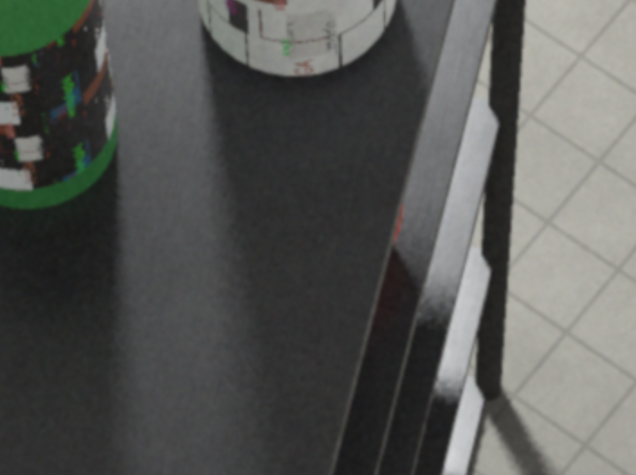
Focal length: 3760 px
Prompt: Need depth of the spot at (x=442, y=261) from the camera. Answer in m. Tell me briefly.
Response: 1.7 metres.

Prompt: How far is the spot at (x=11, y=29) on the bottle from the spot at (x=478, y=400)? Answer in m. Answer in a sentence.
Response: I'd say 0.8 metres.

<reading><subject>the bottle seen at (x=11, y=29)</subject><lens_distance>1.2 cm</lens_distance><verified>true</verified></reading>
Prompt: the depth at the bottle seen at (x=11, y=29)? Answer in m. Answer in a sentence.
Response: About 1.2 metres, going by the photo. Is 1.2 cm a typo?

